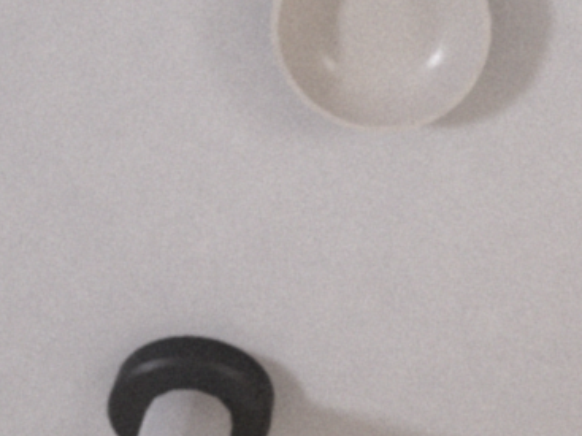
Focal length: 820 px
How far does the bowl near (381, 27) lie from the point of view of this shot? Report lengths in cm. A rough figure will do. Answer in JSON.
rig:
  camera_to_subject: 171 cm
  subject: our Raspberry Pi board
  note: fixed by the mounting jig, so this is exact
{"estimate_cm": 35}

